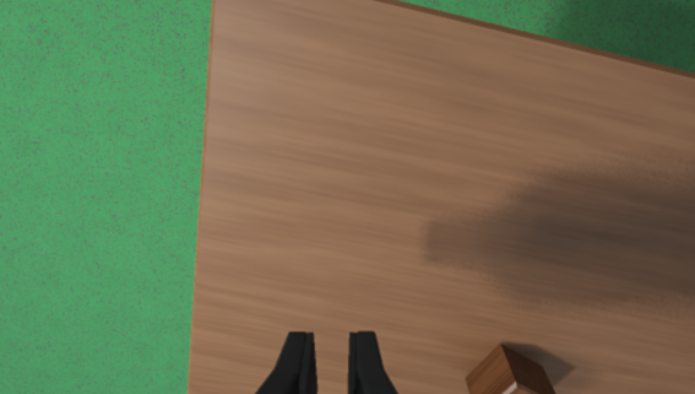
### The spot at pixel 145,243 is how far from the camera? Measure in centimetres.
Approximately 113 cm.

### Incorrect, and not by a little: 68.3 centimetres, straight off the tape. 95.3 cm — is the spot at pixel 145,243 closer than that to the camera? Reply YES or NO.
YES

